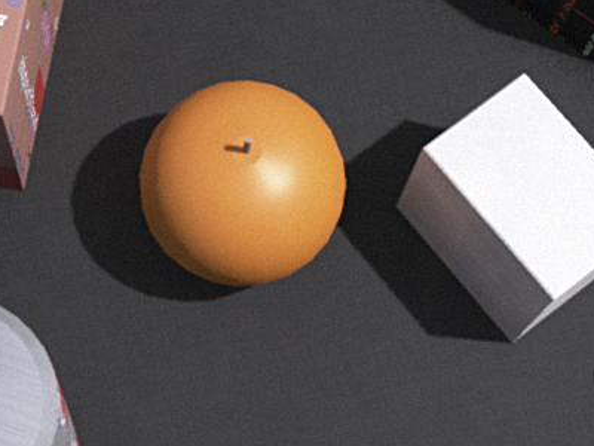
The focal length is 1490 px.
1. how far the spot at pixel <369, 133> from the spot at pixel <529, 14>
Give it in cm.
7.9 cm
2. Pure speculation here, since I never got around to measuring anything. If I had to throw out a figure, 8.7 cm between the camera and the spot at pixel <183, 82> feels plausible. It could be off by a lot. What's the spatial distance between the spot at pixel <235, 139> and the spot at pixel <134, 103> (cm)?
8.5 cm
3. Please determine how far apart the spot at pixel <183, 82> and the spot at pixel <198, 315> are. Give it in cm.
9.2 cm
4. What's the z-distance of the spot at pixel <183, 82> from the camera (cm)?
57 cm
